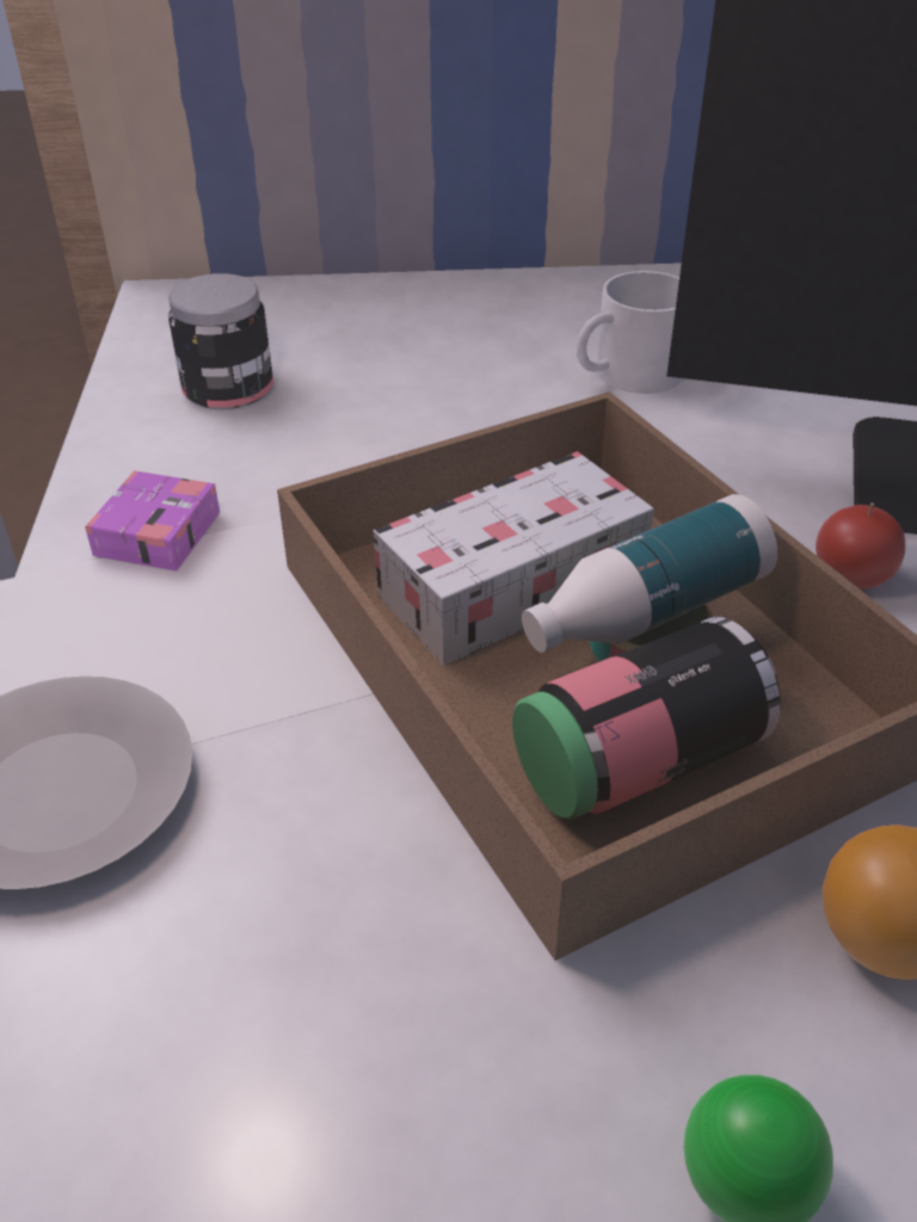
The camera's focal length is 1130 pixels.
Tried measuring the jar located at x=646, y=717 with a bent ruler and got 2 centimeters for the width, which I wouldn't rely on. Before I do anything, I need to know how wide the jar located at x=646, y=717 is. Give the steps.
Depth ≈ 68.9 cm
Opposite edges: (619, 654), (675, 777)
Span in the image = √((675 - 619)² + (777 - 654)²) = 135 px
Physical span = depth × span in the image / focal length = 68.9 × 135 / 1130 = 8.2 cm
